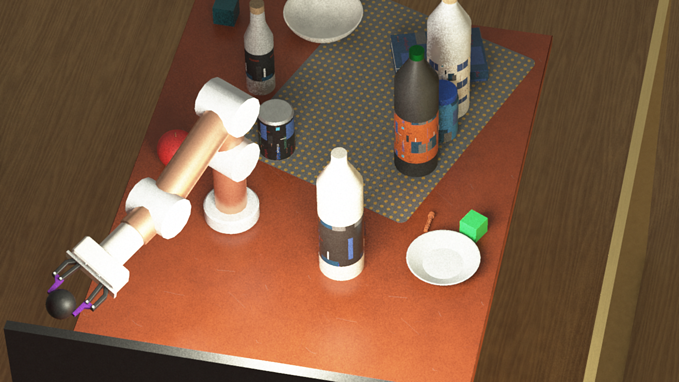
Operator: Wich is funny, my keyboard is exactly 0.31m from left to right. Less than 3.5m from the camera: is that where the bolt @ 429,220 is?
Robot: No.
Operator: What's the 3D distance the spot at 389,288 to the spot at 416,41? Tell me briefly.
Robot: Looks like 0.66m.
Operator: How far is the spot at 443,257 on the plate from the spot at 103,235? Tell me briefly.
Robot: About 1.2m, straight-line.
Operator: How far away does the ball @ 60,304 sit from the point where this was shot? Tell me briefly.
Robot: Close to 4.95m.
